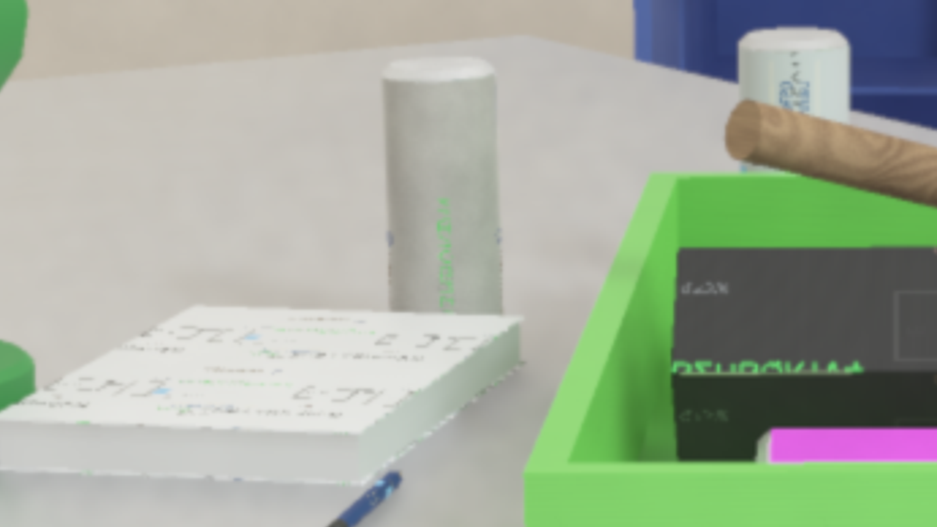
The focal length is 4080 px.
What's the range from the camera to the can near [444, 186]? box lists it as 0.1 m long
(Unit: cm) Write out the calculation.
Actual span = 10.0 cm (as stated)
Opposite edges: (437, 57), (446, 312)
Apparent span = sqrt((446 - 437)**2 + (312 - 57)**2) = 255 px
Depth = focal length * actual span / apparent span = 4080 * 10.0 / 255 = 160.0 cm
